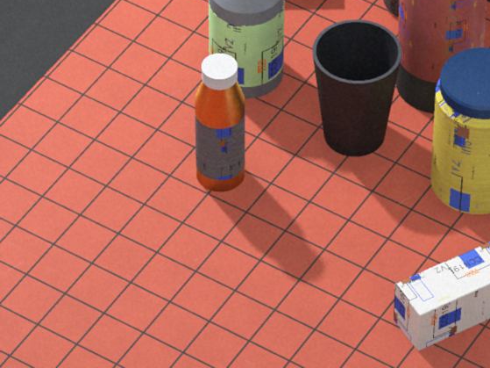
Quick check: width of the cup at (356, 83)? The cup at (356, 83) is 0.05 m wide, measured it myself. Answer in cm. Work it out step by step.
Actual span ~ 5.0 cm (as stated)
Answer: 5.0 cm
